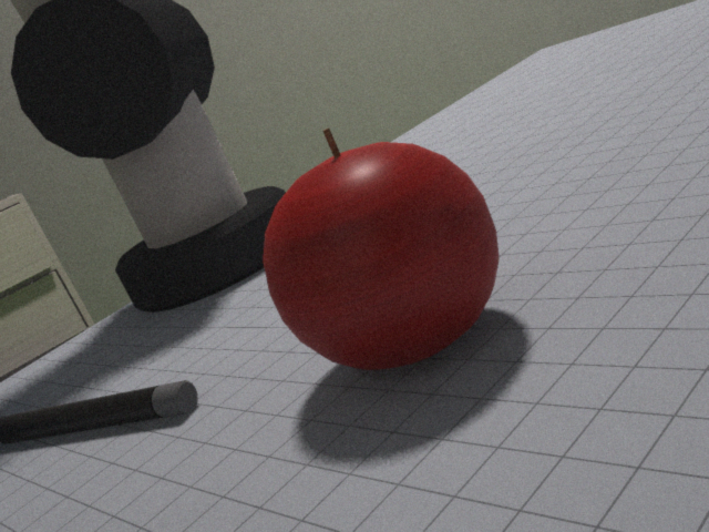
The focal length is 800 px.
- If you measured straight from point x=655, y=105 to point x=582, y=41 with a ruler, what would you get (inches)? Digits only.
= 15.5
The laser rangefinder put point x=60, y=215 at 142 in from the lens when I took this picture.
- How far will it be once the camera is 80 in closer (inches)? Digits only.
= 62
